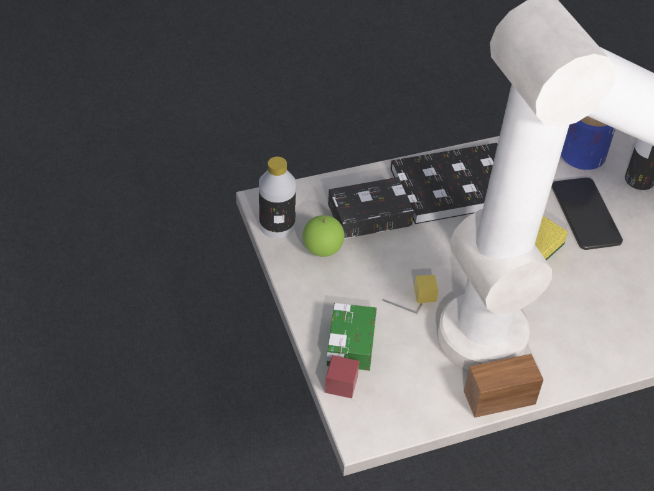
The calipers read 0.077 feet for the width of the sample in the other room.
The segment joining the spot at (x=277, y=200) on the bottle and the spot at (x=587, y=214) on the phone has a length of 1.8 feet.
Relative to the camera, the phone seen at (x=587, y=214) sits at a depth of 6.1 feet.
